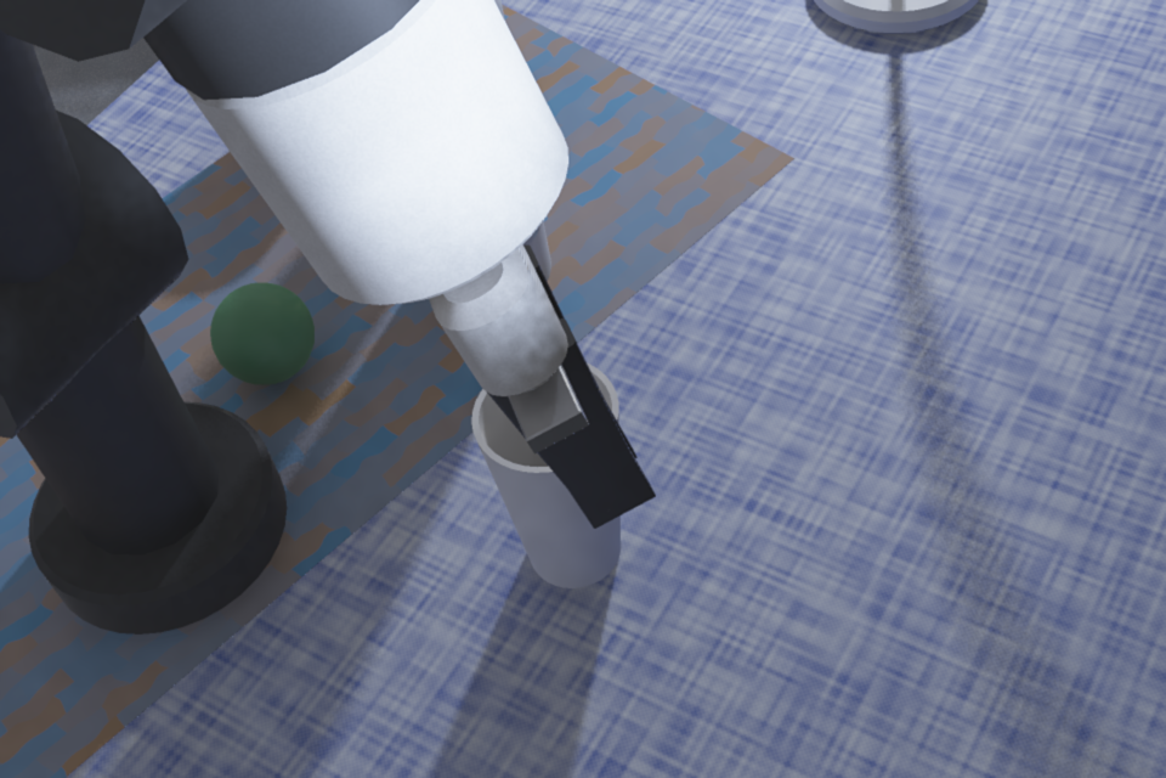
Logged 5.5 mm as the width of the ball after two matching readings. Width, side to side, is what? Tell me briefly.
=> It looks closer to 5.5 cm, so I'd double-check that 5.5 mm.
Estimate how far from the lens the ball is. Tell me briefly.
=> Looks like 80.2 cm.
